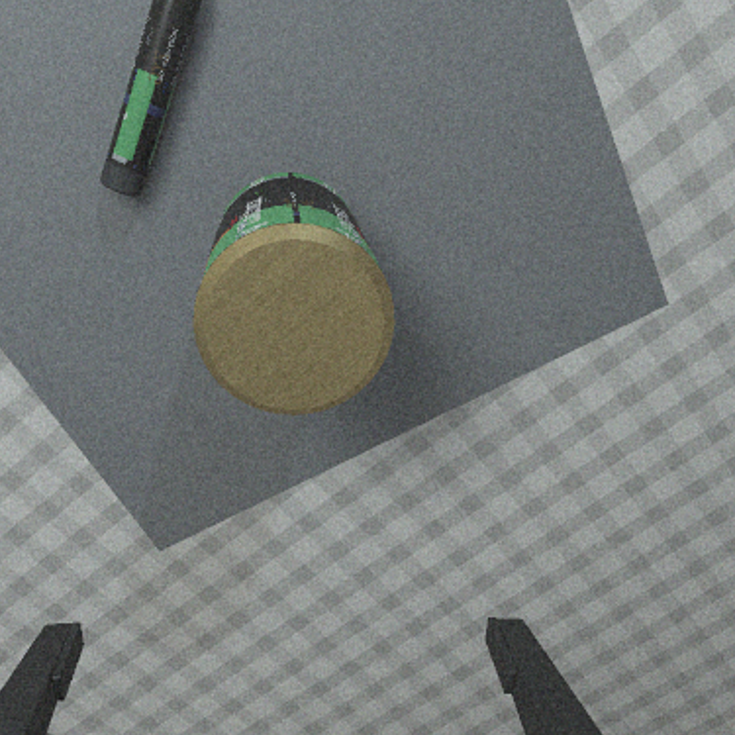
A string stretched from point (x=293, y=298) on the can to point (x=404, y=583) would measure 25.7 cm.
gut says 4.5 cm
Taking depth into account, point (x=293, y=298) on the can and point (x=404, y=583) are 25.7 cm apart.
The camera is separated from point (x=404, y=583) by 43.2 cm.
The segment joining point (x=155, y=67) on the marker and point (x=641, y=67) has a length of 21 cm.
